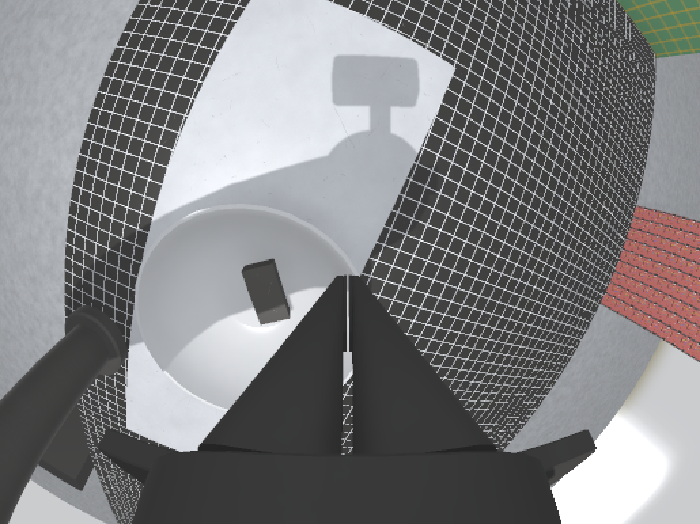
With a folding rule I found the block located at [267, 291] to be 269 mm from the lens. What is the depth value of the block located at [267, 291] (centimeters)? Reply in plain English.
The block located at [267, 291] has a depth from the camera of 26.9 cm.
